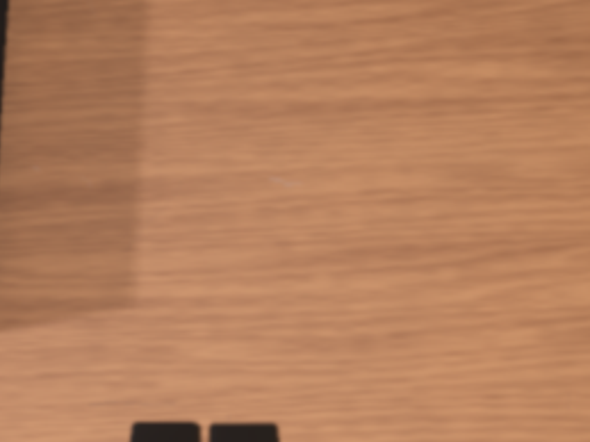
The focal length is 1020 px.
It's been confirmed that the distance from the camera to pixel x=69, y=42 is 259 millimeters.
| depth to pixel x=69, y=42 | 259 millimeters. |
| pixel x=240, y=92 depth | 257 millimeters. |
